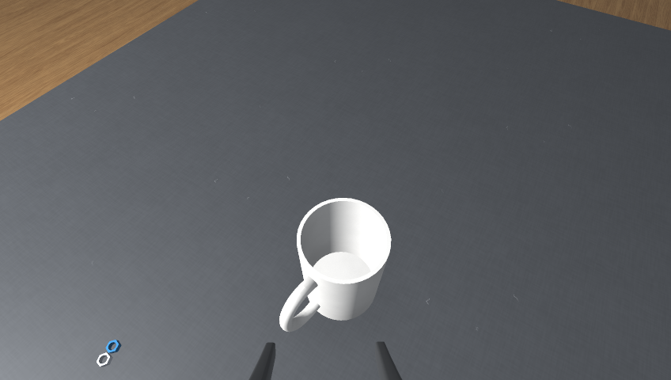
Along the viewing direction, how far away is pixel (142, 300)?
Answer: ~330 millimetres
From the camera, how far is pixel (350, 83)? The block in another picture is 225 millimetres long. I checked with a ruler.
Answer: ~512 millimetres
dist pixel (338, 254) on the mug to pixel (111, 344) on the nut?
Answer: ~222 millimetres
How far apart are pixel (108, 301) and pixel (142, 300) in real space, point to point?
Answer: ~33 millimetres
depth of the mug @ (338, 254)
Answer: ~354 millimetres
